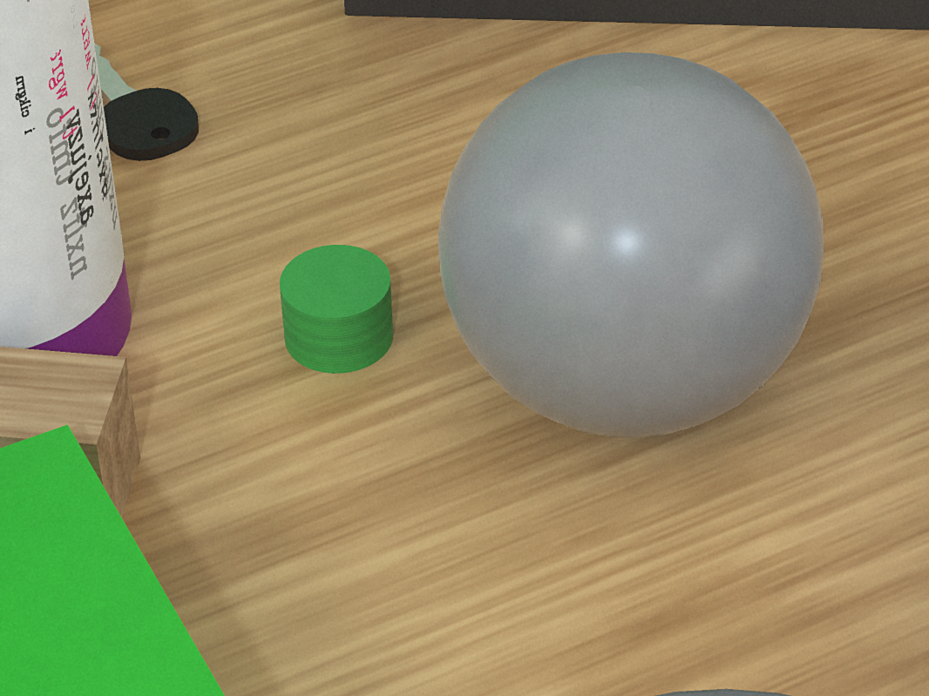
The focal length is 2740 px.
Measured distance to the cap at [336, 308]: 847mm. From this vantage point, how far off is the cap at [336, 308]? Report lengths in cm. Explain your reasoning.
Depth = 84.7 cm (given)
There's nothing to calculate: the depth is 84.7 cm.
